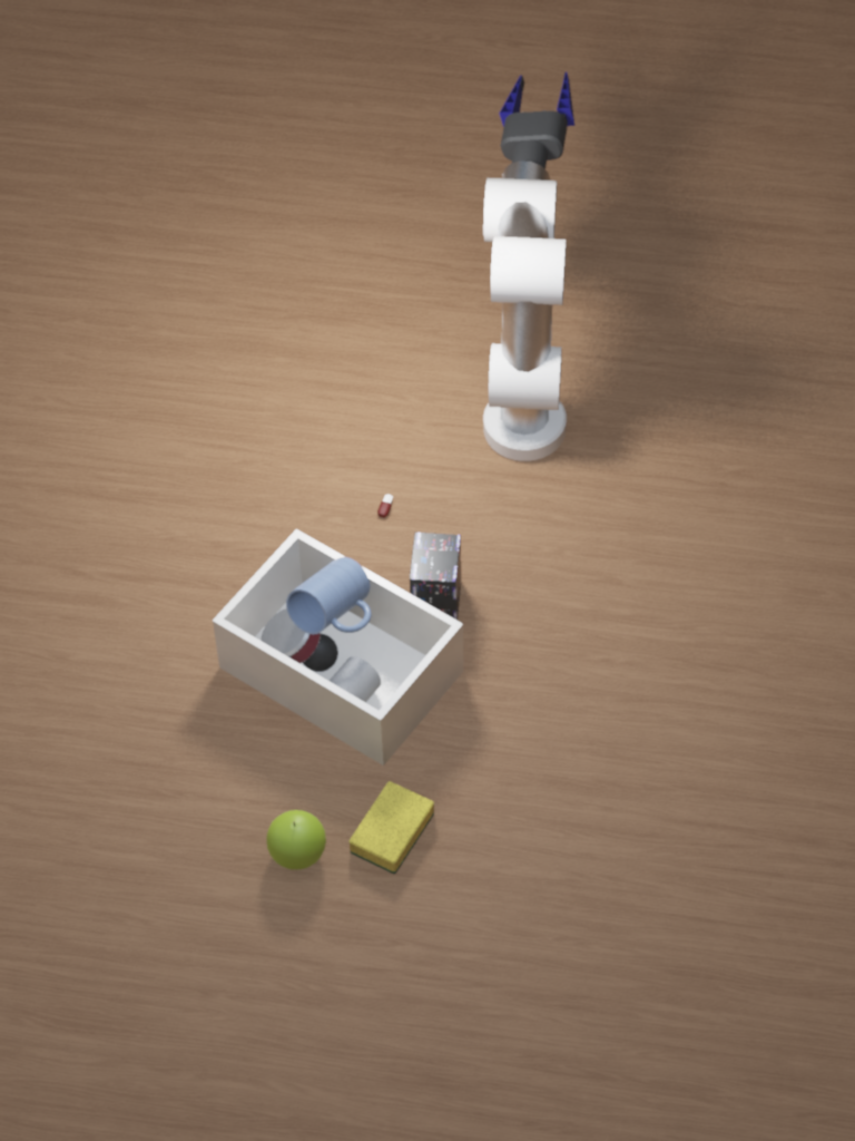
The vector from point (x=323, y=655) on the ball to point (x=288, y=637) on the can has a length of 0.06 m.
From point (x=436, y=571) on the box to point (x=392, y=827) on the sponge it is 0.4 m.
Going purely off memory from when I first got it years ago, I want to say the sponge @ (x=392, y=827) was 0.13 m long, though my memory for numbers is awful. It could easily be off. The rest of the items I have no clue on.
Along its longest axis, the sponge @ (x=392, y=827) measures 0.12 m.
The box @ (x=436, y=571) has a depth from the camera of 4.11 m.
